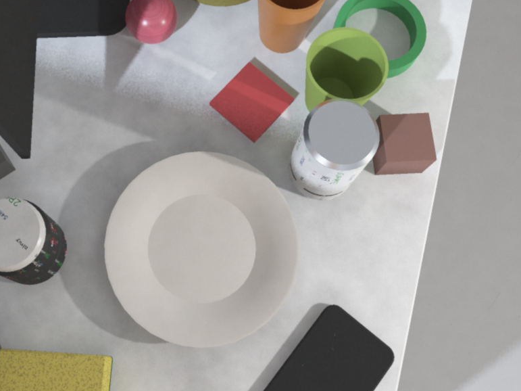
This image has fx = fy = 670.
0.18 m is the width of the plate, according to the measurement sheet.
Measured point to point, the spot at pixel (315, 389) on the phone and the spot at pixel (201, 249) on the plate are 0.159 m apart.
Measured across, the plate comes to 0.18 m.
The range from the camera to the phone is 0.591 m.
